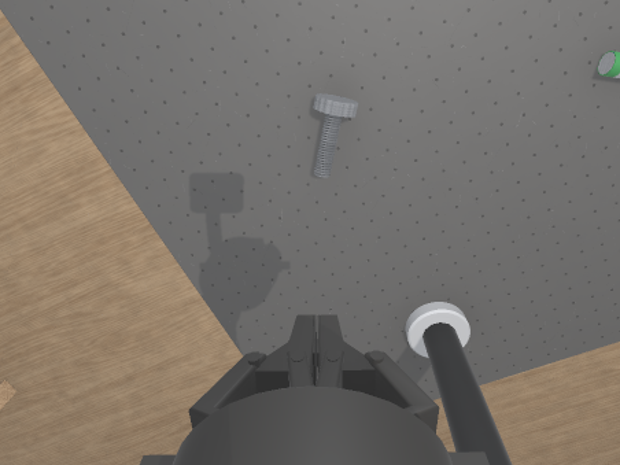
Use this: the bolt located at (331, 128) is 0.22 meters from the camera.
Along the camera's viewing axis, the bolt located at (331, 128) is 0.22 meters out.
